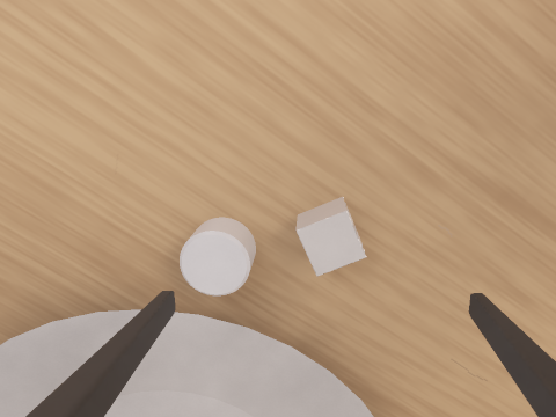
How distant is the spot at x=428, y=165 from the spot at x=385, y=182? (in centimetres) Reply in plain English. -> I'd say 2 centimeters.
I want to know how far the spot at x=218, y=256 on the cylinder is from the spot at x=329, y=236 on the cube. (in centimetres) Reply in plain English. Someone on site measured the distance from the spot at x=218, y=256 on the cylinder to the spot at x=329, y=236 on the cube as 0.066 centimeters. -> About 4.6 centimeters, going by the photo. Is 0.066 centimeters a typo?
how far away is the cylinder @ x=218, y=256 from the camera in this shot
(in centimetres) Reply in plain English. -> Roughly 16.9 centimeters from the viewpoint.
